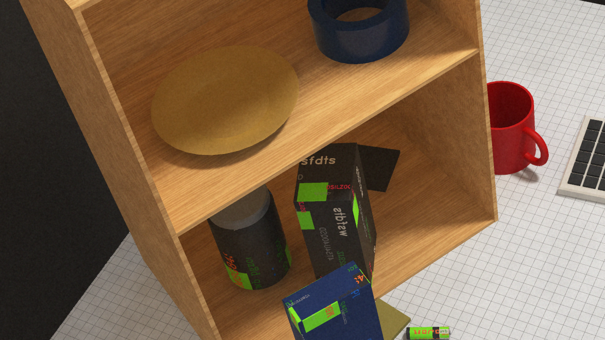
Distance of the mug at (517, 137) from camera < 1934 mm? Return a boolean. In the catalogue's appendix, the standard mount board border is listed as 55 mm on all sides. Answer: True.
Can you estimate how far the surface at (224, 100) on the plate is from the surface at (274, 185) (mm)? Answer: 327 mm.
